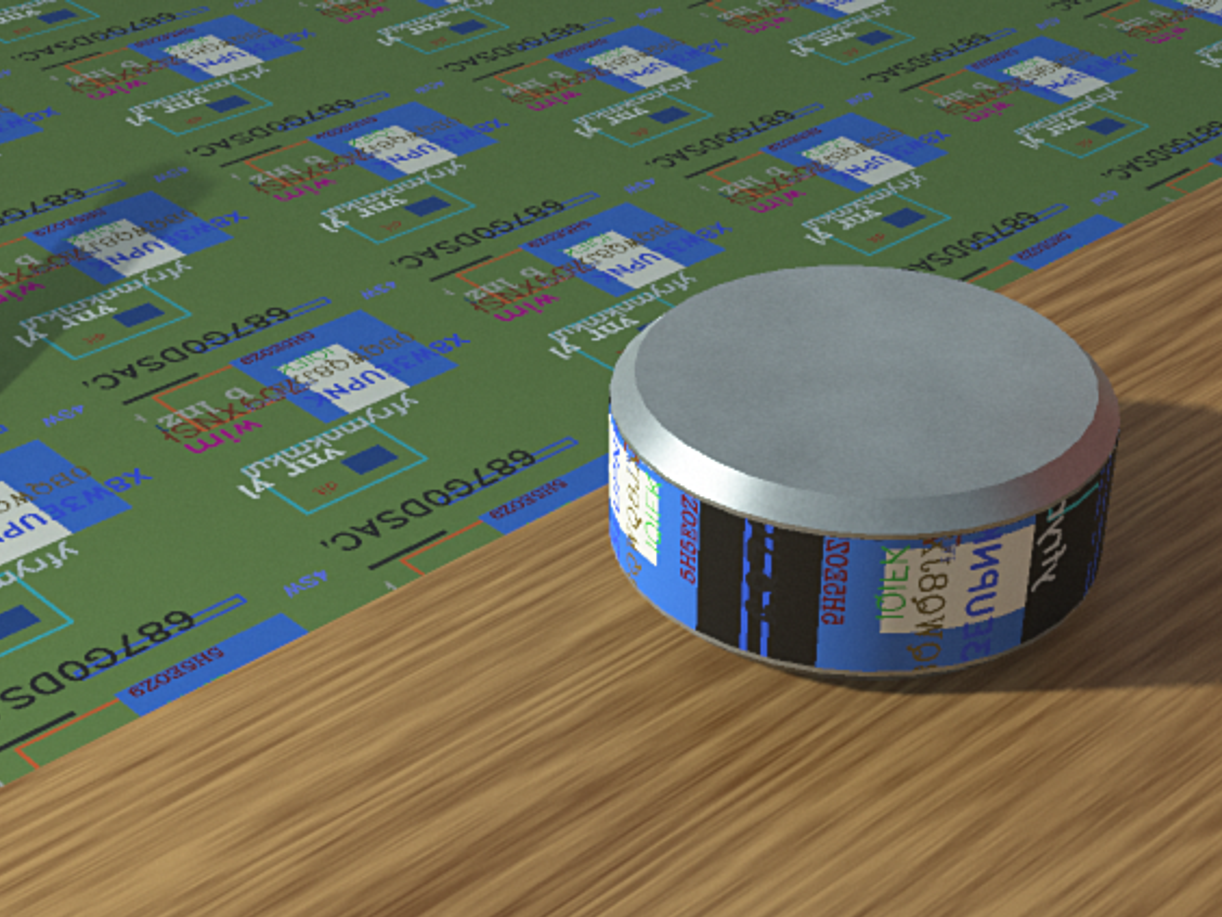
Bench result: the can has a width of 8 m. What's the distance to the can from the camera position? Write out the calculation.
8 m can't be right, so I'll go by the picture.
Physical span: about 8.1 cm
Edge pixels: (609, 473), (1112, 473)
Apparent span = 1112 - 609 = 503 px
Focal length: about 2330 px
Distance = focal length * physical span / apparent span = 2330 * 8.1 / 503 = 37.5 cm
